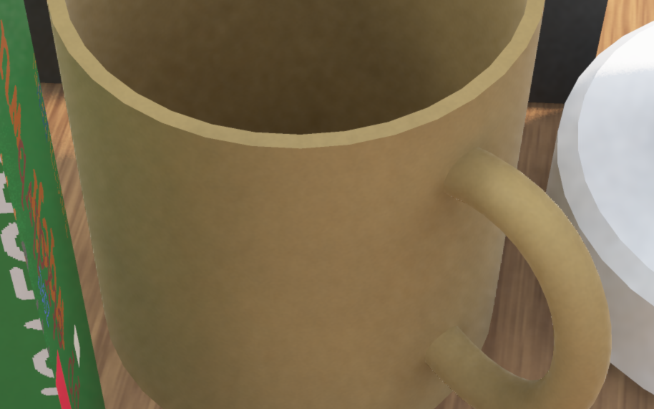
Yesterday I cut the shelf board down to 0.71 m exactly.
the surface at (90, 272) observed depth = 0.337 m.
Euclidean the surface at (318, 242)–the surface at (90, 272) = 0.101 m.
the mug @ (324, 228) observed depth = 0.249 m.
